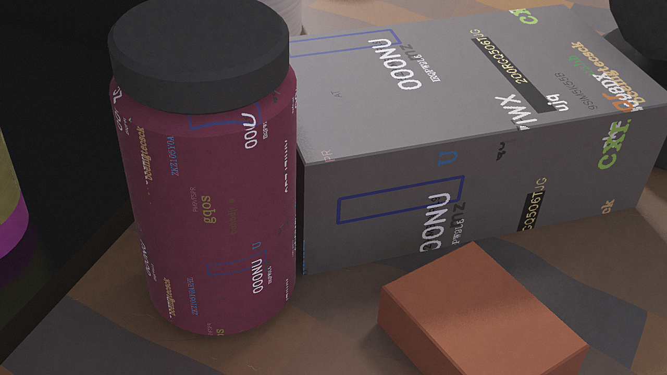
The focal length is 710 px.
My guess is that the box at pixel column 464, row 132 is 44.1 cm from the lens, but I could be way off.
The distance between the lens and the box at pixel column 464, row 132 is 28.7 cm.
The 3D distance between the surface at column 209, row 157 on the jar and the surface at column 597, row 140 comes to 17.9 cm.
